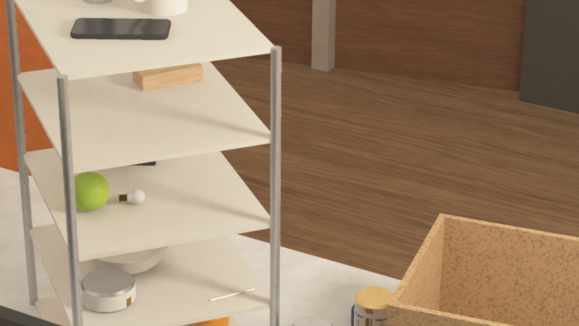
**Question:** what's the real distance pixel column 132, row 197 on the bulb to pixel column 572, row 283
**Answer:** Close to 2.3 feet.

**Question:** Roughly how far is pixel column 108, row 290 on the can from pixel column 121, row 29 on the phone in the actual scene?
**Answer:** ~1.3 feet

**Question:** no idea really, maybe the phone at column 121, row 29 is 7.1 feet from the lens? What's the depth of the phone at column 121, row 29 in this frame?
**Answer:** Roughly 6.9 feet from the viewpoint.

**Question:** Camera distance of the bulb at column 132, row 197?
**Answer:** It's roughly 7.3 feet from the lens.

